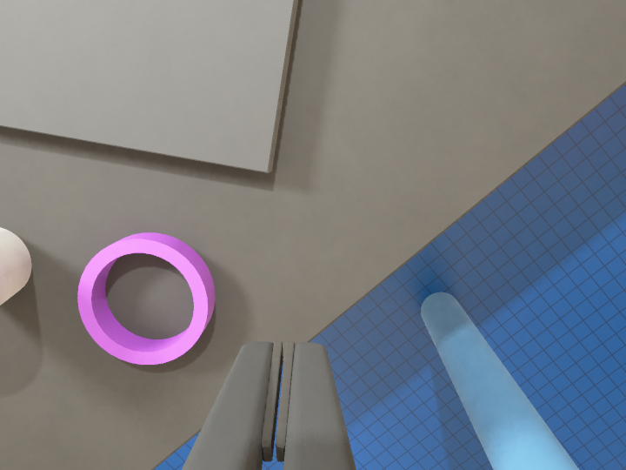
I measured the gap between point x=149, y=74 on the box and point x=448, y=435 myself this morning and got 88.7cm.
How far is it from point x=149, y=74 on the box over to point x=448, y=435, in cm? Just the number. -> 88.7
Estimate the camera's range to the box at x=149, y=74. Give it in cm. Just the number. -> 26.2
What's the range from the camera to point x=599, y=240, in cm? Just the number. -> 87.6
